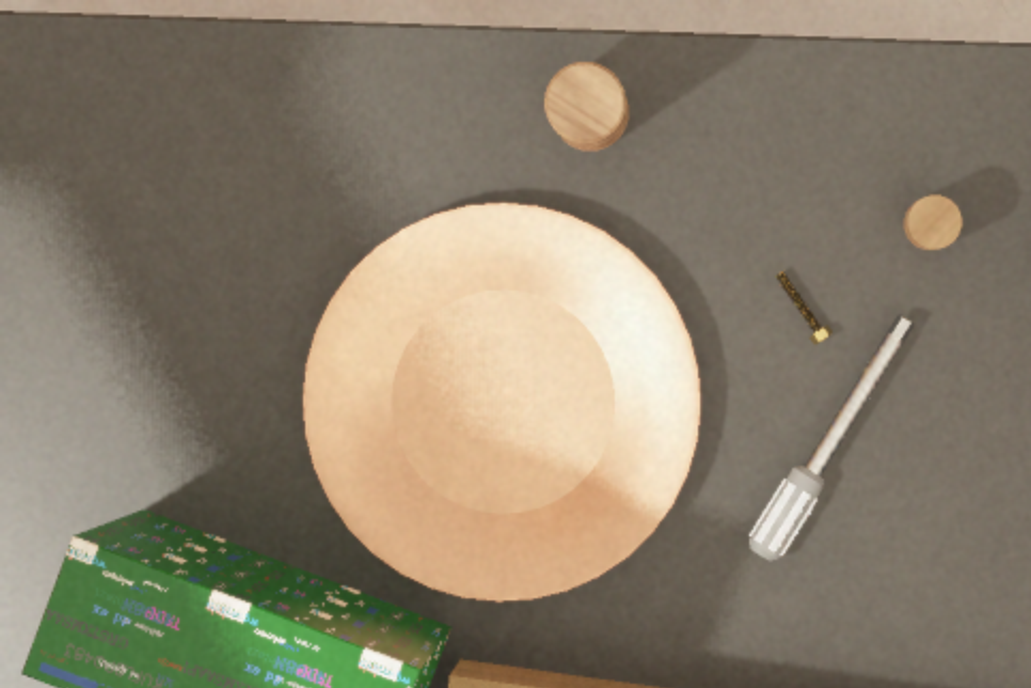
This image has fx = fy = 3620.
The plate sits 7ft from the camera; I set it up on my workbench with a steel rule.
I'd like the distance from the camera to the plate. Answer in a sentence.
In camera coordinates, the plate has a depth of 7ft.
